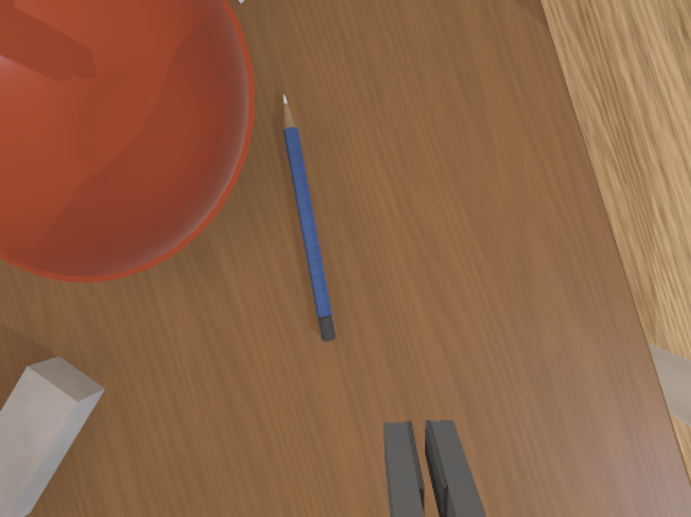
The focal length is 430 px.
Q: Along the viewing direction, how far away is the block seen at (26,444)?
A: about 26.1 cm
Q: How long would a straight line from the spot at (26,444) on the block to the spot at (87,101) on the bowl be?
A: about 20.5 cm
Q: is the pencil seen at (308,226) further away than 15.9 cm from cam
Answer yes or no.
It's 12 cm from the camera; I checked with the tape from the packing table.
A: no
